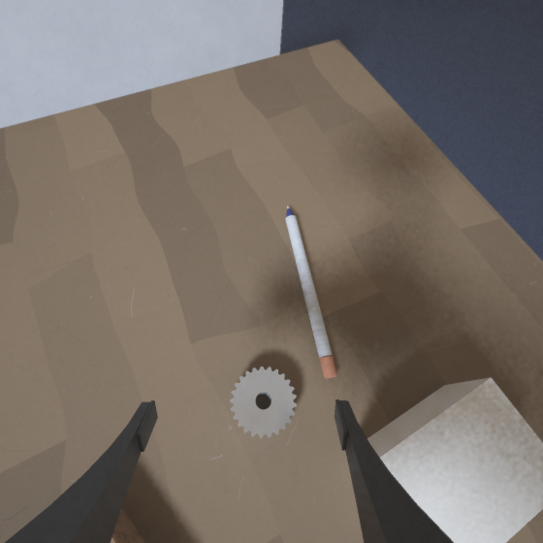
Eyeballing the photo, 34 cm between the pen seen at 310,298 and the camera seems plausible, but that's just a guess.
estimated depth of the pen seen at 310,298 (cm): 24.3
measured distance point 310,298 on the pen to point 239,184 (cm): 13
